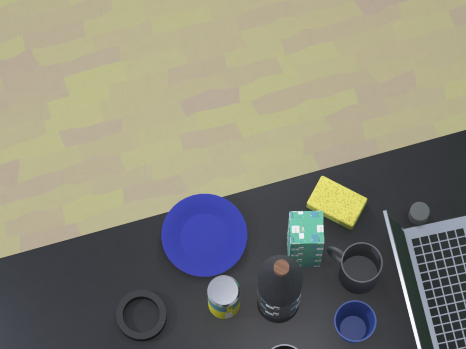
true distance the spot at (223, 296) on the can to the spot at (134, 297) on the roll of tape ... 0.7 feet
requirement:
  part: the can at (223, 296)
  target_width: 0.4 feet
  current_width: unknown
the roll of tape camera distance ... 12.3 feet
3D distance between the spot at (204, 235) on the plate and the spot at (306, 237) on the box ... 0.9 feet
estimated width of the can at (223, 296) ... 0.2 feet
